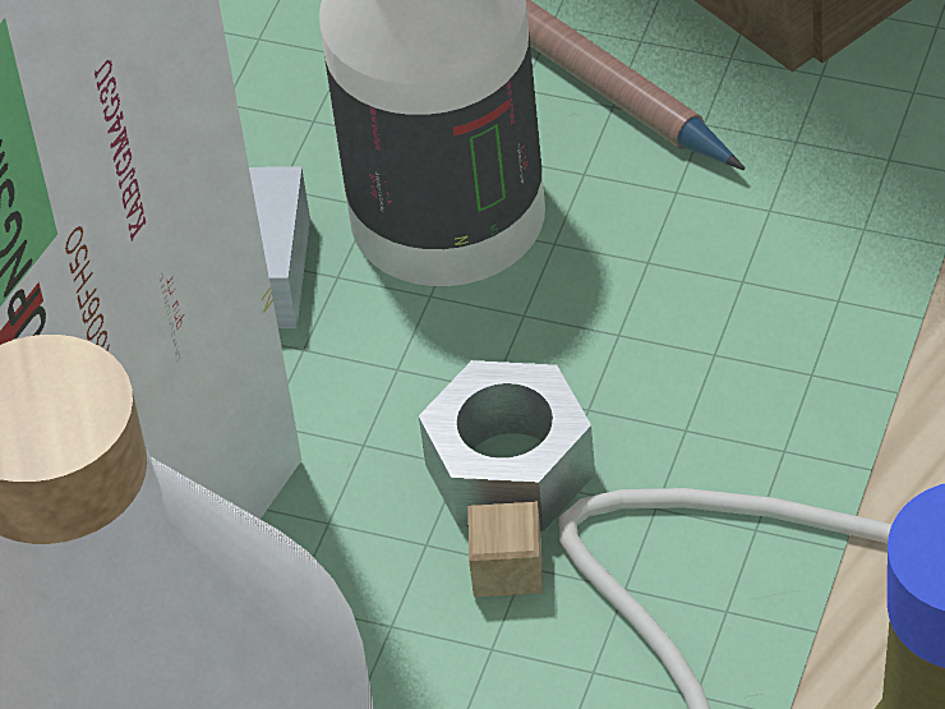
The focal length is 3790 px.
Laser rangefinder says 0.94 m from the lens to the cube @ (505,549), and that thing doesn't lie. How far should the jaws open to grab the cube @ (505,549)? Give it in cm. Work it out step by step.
Depth ~ 94.0 cm, as given
Endpoints: (468, 550), (540, 547)
Size in pixels = sqrt((540 - 468)**2 + (550 - 547)**2) = 72 px
Actual size = depth * size in pixels / focal length = 94.0 * 72 / 3790 = 1.8 cm
